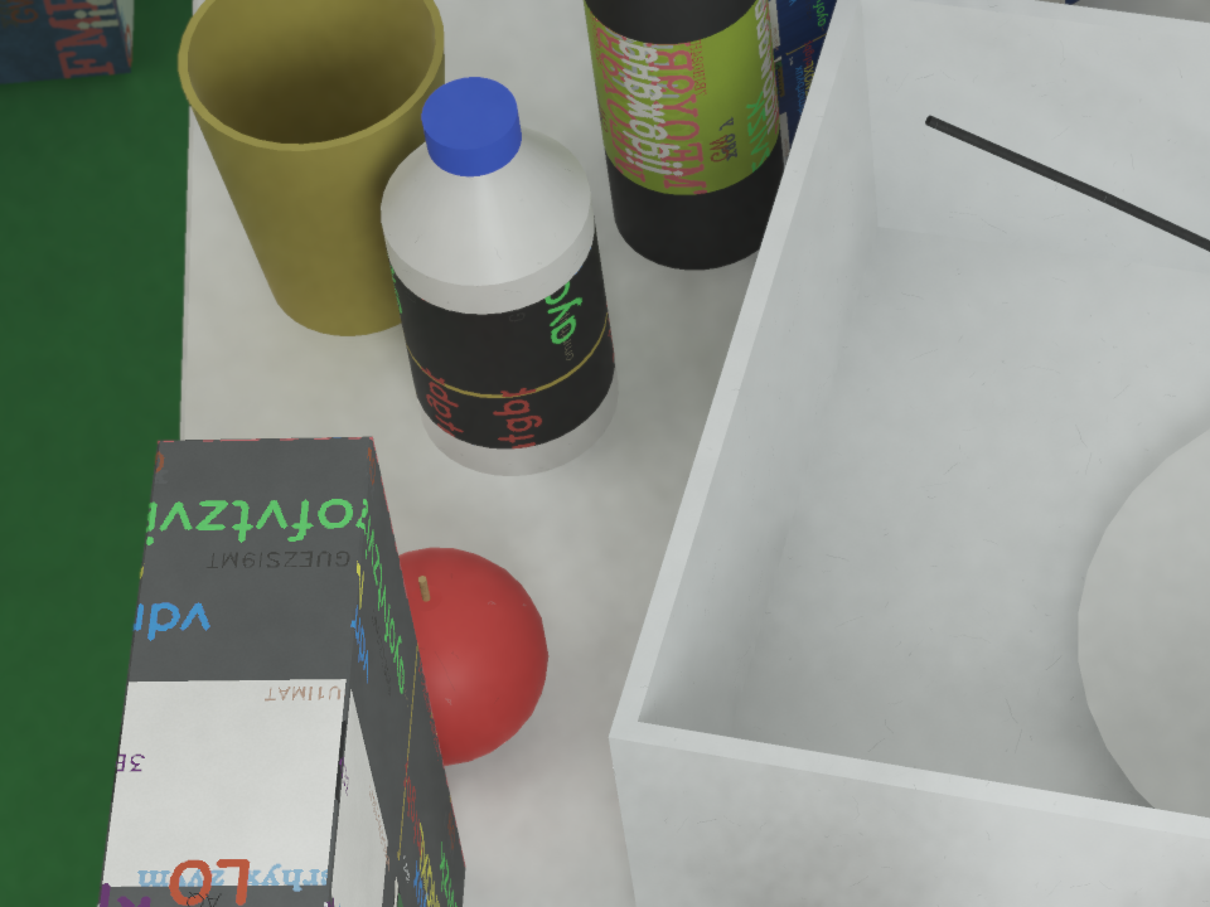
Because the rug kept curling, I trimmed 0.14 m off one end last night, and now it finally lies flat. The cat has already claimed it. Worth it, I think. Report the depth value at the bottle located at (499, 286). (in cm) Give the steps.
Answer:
Actual size: about 6.6 cm
Opposite edges: (396, 295), (599, 256)
Size in the image = sqrt((599 - 396)^2 + (295 - 256)^2) = 207 px
Focal length: about 4820 px
Depth = focal length * actual size / size in the image = 4820 * 6.6 / 207 = 153.7 cm
